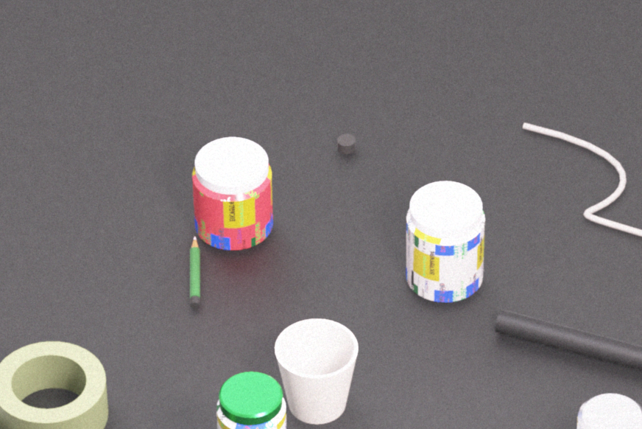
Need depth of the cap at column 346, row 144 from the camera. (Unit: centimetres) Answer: Its depth is about 381 cm.
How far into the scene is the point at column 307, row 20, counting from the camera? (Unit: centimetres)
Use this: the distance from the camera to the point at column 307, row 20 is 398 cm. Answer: The camera is 398 cm from the point at column 307, row 20.
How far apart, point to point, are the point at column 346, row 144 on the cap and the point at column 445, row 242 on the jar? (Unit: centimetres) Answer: It comes to 27 cm.
